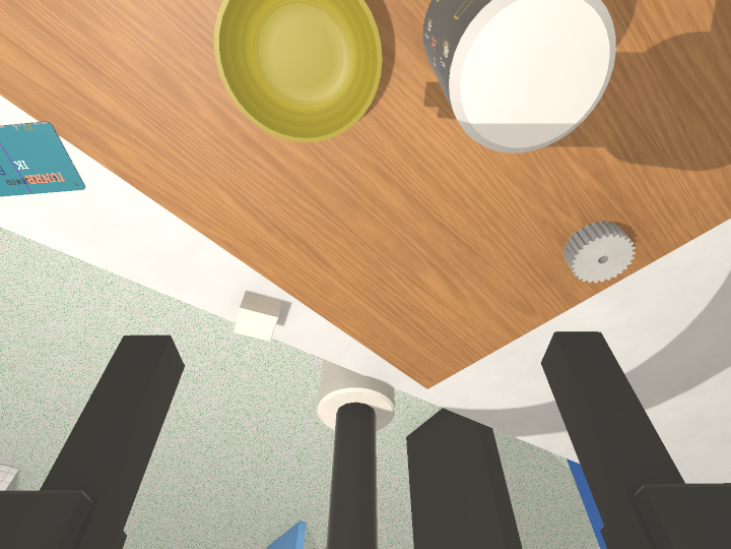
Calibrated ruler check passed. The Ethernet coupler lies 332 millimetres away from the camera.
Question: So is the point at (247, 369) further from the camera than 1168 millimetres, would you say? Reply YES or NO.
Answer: YES

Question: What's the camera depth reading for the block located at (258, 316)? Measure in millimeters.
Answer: 389 millimetres

